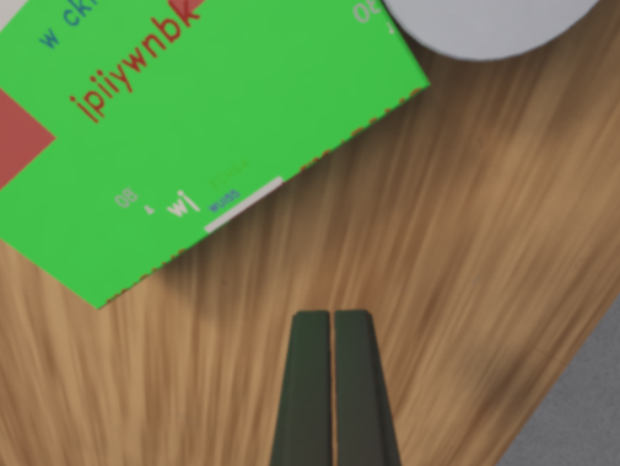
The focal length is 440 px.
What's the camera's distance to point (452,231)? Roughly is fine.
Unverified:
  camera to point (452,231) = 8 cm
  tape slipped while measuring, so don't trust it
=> 15 cm
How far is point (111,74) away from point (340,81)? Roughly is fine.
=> 5 cm
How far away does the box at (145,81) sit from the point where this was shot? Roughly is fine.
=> 10 cm
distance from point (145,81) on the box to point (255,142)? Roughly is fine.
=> 3 cm
